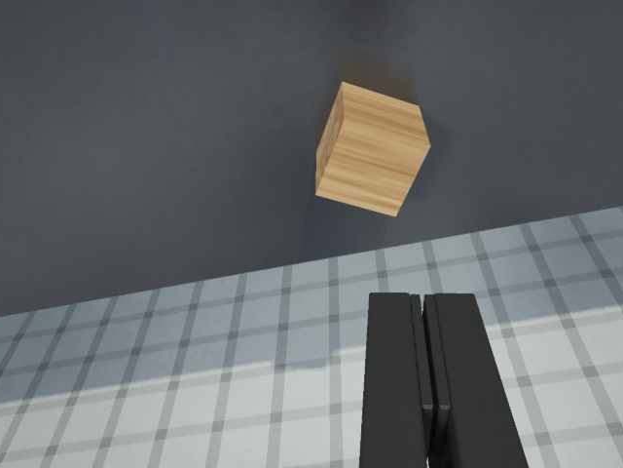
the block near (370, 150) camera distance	134 millimeters.
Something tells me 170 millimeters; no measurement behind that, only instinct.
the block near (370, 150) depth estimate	134 millimeters.
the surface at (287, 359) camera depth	273 millimeters.
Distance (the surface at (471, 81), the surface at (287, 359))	169 millimeters.
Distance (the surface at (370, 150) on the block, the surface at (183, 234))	71 millimeters.
